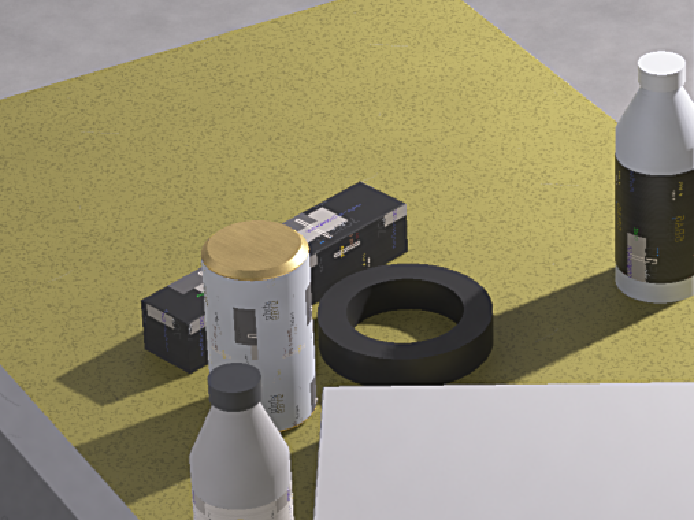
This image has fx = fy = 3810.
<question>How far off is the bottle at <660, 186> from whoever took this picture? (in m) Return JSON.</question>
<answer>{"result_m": 2.44}</answer>
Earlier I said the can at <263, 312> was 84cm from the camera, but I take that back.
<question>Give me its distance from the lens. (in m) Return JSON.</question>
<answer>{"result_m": 2.33}</answer>
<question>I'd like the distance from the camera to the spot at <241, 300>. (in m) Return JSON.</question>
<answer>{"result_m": 2.32}</answer>
